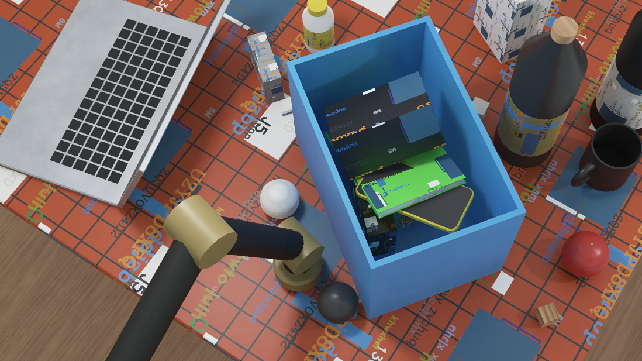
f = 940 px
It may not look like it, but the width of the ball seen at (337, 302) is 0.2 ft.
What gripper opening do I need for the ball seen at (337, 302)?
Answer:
From what you told me, 0.2 ft.
